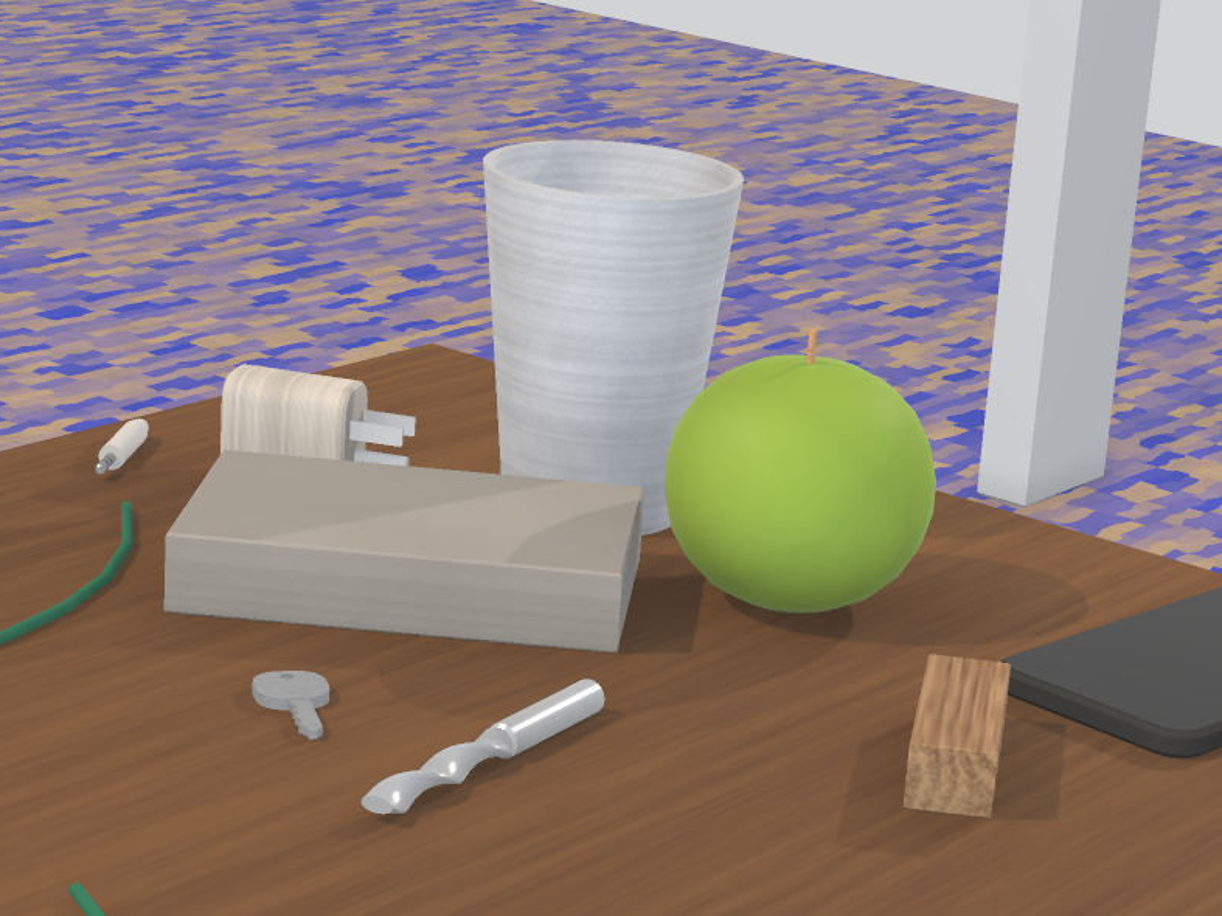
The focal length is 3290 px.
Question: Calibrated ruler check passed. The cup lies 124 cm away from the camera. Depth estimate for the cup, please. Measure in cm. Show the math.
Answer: Depth = 124.0 cm (your figure)
No estimate is needed, so the answer is 124.0 cm.
